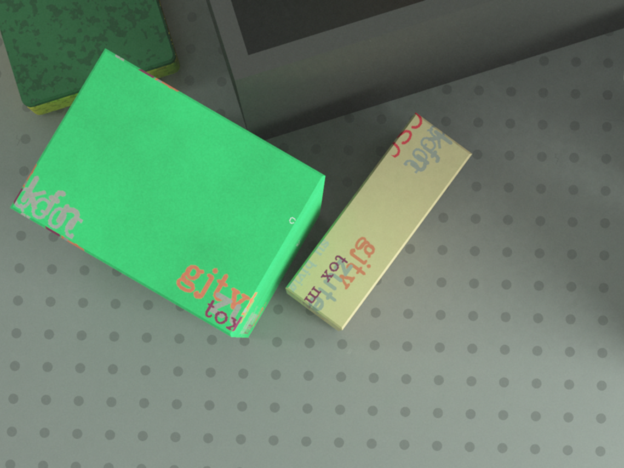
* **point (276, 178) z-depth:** 20.6 in
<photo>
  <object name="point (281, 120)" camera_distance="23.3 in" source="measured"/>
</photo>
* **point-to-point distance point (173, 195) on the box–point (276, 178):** 1.3 in
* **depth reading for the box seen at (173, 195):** 18.8 in
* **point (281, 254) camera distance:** 19.3 in
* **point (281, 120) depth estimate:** 23.3 in
